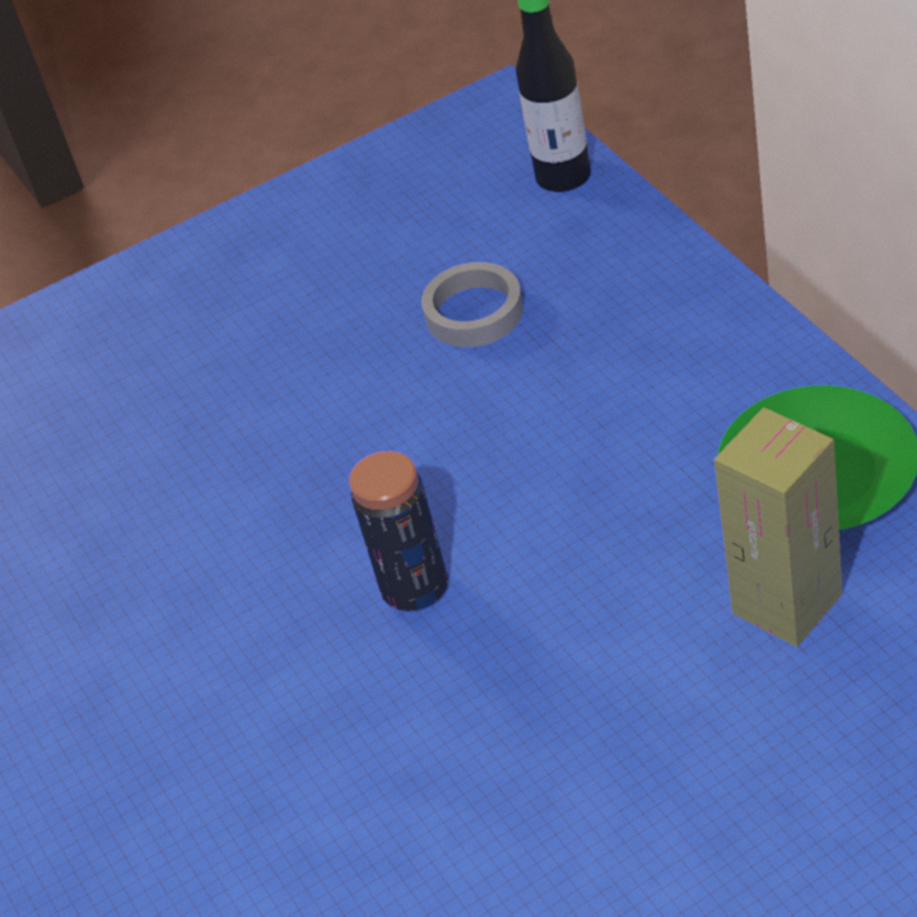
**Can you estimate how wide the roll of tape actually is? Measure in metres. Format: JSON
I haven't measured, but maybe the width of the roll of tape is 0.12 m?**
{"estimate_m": 0.09}

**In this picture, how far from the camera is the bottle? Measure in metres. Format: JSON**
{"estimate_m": 2.07}

